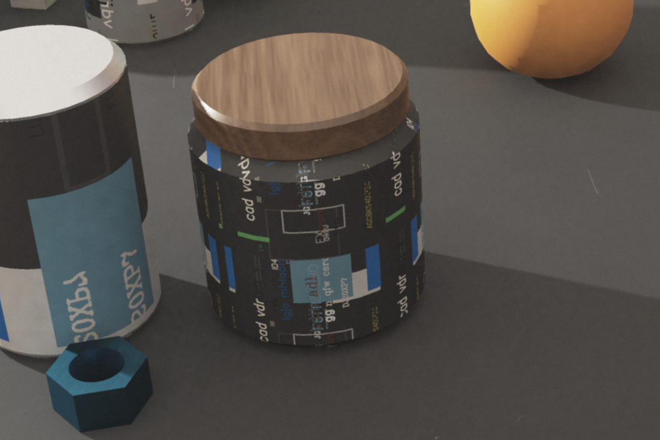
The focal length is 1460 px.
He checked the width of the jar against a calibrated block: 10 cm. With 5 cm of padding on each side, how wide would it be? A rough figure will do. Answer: 20 cm
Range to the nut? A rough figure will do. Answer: Approximately 62 cm
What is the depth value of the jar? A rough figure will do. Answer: Approximately 61 cm
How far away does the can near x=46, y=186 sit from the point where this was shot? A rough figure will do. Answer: Approximately 62 cm
